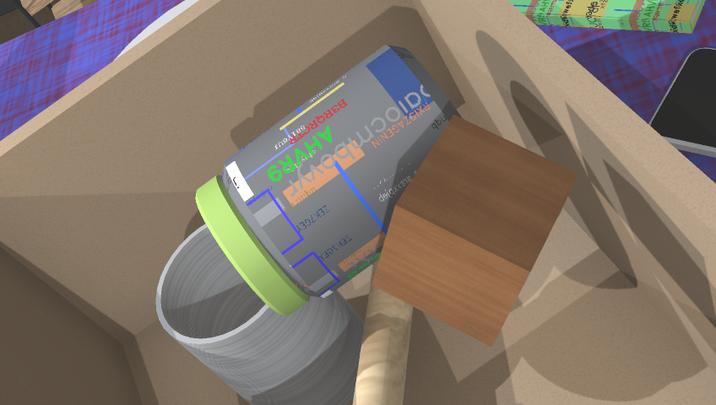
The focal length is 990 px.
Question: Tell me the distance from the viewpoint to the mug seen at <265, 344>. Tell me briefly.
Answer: 487 millimeters or so.

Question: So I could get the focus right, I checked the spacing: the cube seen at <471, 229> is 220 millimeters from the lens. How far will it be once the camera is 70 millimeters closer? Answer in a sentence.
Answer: Going by the figure you gave, it's 150 millimeters.

